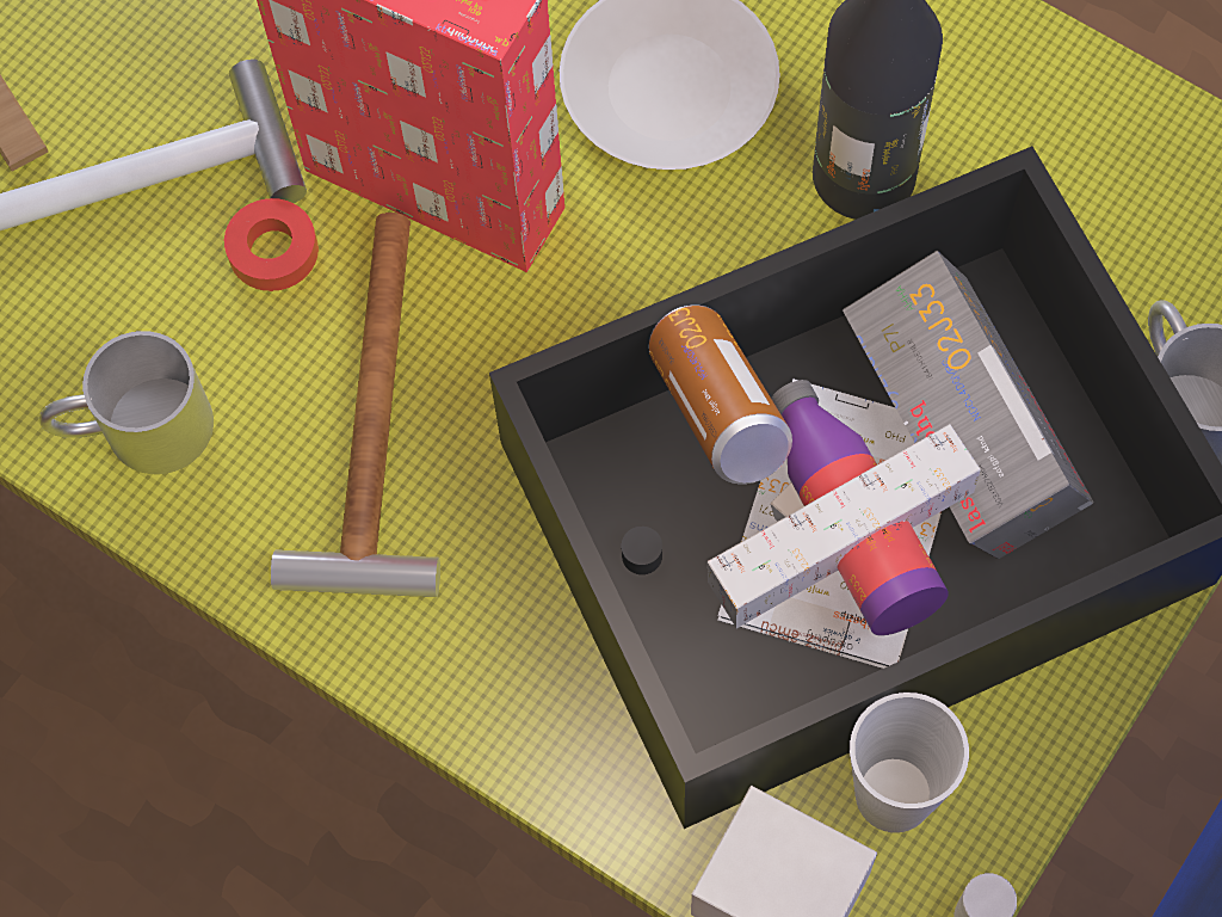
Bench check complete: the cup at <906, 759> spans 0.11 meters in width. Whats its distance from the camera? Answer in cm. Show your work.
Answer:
Real size = 11.0 cm (given)
Edges: (857, 802), (949, 710)
Size in pixels = √((949 - 857)² + (802 - 710)²) = 130 px
Focal length ≈ 2420 px
Distance from the camera = focal length × real size / size in pixels = 2420 × 11.0 / 130 = 204.8 cm
